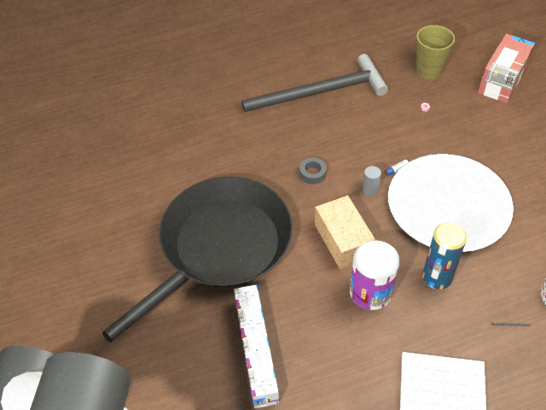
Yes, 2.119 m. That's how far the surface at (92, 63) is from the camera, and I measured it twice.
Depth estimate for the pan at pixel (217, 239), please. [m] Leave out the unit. 1.71
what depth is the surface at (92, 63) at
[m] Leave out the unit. 2.119
